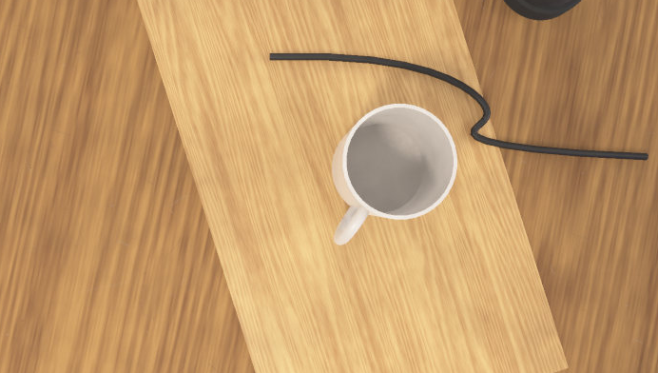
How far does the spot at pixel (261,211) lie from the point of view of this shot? 54.8 centimetres
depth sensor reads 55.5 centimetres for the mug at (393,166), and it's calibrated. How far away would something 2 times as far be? 111 centimetres
